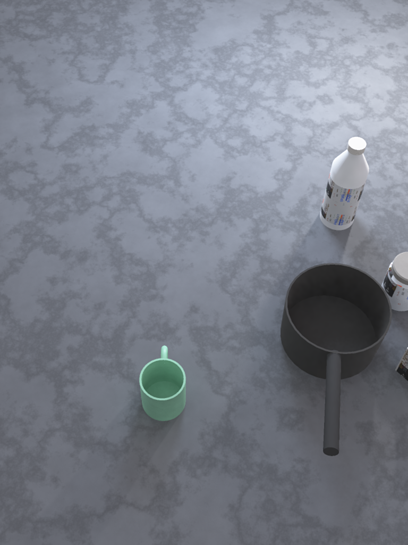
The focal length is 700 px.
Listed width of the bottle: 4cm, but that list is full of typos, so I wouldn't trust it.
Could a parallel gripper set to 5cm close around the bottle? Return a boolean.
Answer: False
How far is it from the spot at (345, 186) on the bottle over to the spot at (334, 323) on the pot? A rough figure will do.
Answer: 24cm or so.
